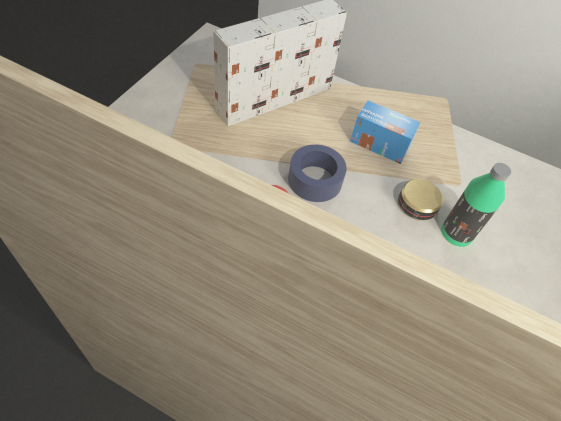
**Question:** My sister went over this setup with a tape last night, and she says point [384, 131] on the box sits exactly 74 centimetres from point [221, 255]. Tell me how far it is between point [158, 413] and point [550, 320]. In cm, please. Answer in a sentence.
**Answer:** I get 186.5 centimetres.

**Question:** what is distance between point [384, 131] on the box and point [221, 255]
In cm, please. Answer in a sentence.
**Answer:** It's 74 centimetres, as stated.

